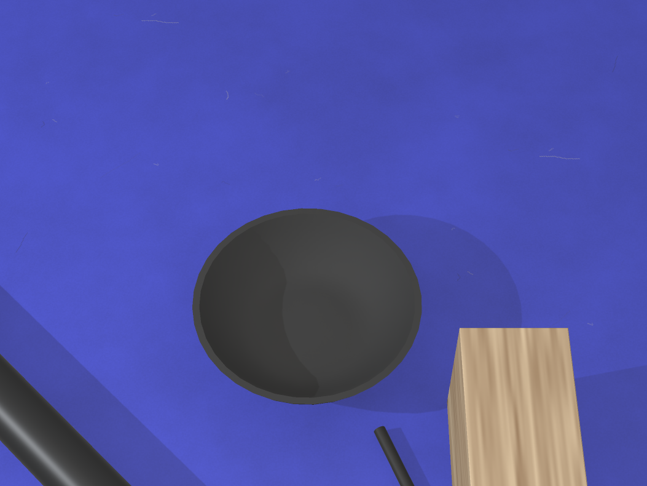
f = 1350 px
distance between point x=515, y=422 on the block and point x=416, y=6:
11.1 inches
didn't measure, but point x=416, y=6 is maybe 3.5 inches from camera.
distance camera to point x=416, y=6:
27.9 inches
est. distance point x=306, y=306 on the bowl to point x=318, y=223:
1.5 inches
